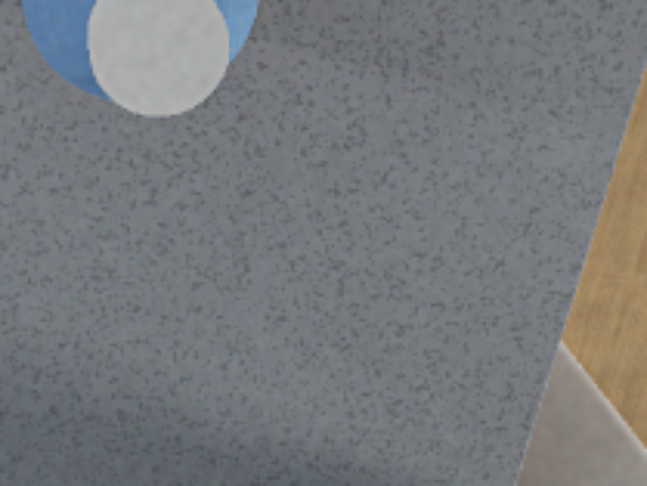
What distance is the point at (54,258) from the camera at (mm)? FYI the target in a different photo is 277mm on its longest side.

Approximately 466mm

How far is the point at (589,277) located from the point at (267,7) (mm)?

Approximately 1145mm

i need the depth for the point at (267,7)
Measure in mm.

Approximately 442mm

